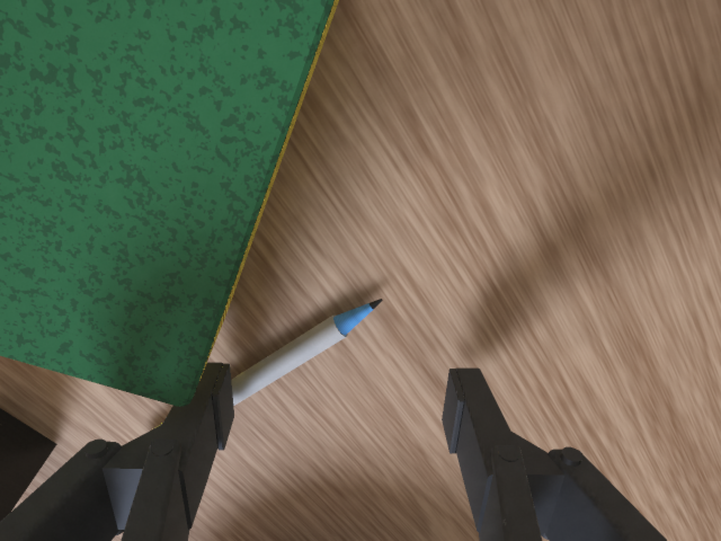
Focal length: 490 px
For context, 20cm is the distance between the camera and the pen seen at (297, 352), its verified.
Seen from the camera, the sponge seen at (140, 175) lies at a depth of 12cm.
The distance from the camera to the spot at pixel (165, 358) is 15cm.
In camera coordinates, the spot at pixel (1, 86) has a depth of 11cm.
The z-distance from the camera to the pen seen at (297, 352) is 20cm.
